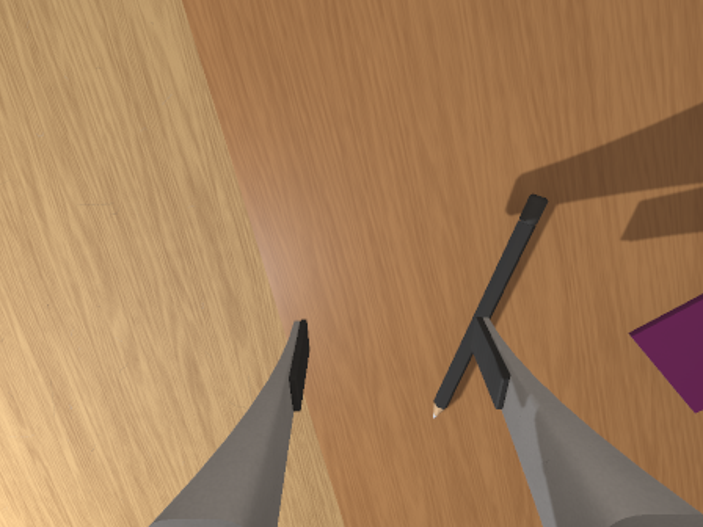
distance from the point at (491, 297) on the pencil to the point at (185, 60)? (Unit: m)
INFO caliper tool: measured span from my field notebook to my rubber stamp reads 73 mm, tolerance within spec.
Roughly 0.202 meters.
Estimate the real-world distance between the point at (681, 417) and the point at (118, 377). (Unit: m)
Roughly 0.348 meters.
